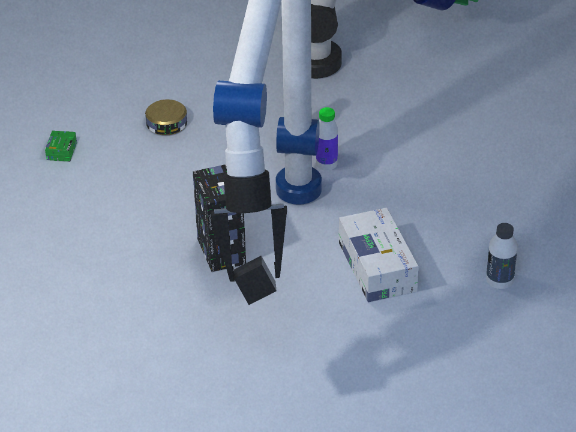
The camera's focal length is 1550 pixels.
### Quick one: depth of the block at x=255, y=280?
8 feet

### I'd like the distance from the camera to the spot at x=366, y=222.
9 feet

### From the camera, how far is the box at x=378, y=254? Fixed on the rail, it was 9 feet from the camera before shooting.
9 feet

